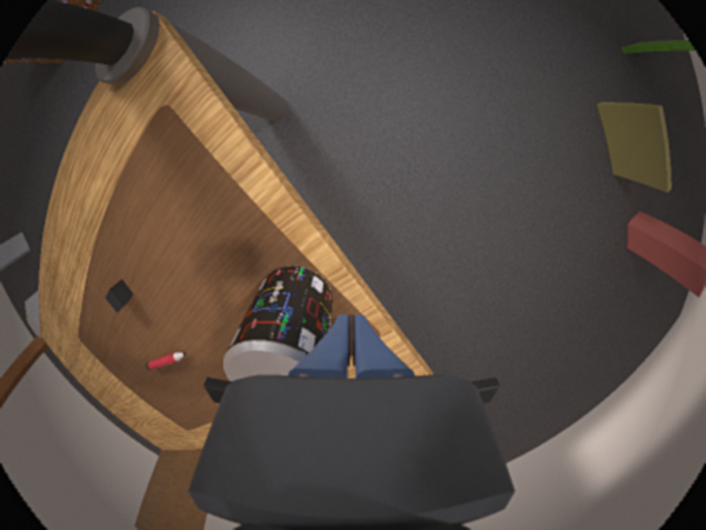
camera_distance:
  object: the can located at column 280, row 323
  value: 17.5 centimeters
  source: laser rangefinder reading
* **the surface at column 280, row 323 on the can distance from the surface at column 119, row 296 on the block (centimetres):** 29.7
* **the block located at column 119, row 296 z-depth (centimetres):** 25.1
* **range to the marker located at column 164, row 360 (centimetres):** 31.9
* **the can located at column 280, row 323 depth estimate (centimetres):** 17.5
